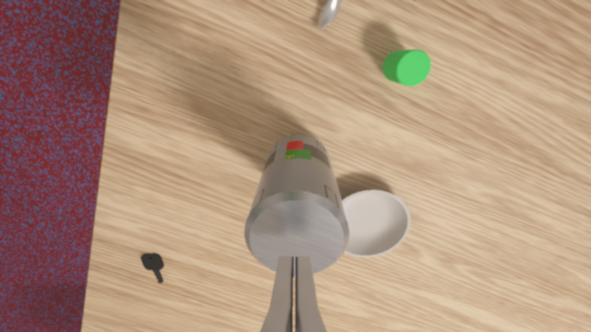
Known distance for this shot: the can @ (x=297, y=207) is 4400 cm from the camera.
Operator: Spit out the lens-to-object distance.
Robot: 4400 cm can't be right. It looks like about 14.9 cm.
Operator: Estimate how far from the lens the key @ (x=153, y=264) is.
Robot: Around 32.7 cm.
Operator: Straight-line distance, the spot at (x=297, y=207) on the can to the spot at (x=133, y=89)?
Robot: Around 20.5 cm.
